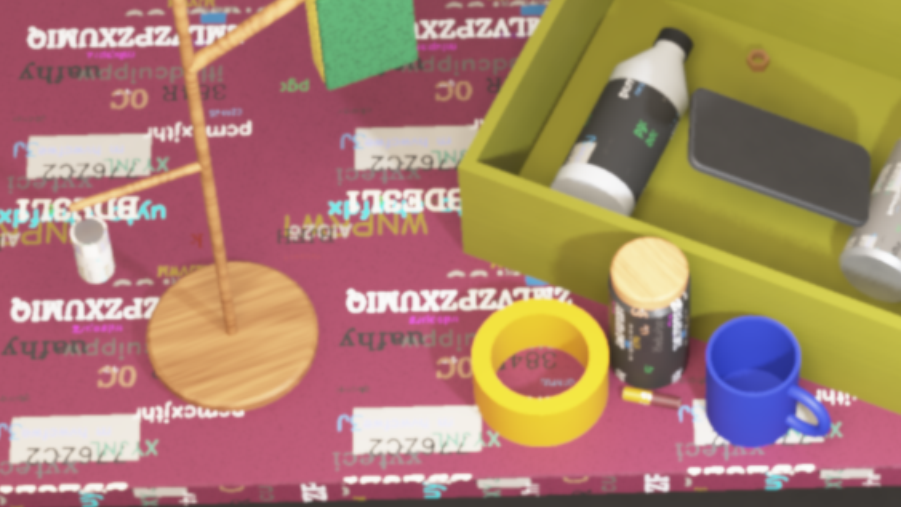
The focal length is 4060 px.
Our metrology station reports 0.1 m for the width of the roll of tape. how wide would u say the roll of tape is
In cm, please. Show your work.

Actual size: about 10.0 cm (your figure)
So the width is 10.0 cm.
